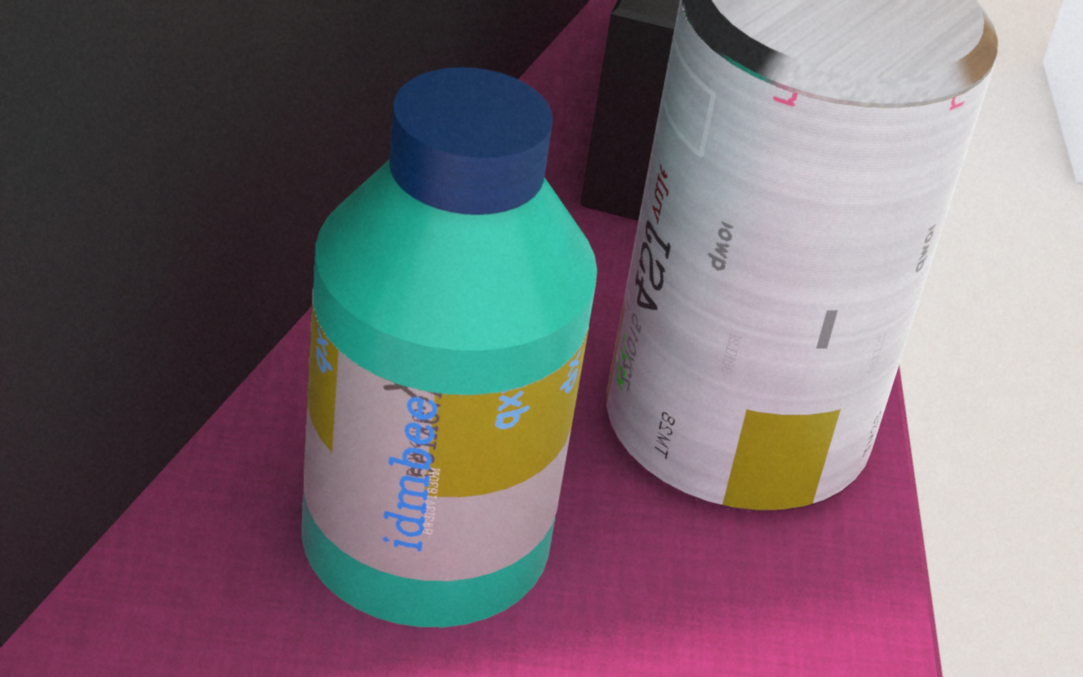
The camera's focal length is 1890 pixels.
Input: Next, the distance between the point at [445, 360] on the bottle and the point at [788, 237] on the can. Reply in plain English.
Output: About 80 mm.
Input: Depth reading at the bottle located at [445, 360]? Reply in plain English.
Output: It's roughly 358 mm from the lens.
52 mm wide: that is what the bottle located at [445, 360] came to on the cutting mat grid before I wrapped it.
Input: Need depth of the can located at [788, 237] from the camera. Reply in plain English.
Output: It's 370 mm away.
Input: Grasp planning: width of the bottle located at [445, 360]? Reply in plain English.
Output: I'll go with the given 52 mm.
